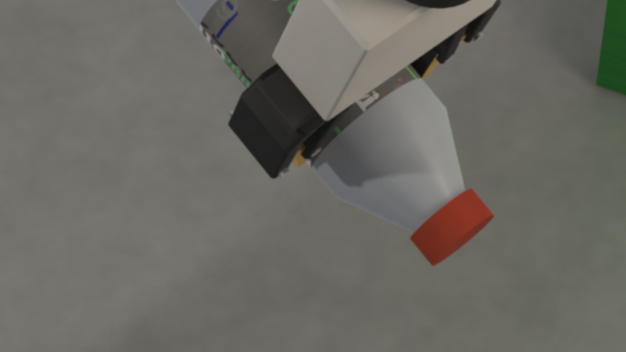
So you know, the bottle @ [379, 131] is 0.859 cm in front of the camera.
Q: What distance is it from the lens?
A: I think there's been a mix-up: it looks like 0.859 meters, not 0.859 cm.
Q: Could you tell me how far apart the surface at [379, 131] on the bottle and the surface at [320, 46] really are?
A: 0.082 meters
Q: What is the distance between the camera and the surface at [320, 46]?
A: 0.785 meters
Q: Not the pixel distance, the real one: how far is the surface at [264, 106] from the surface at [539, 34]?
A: 1.571 meters
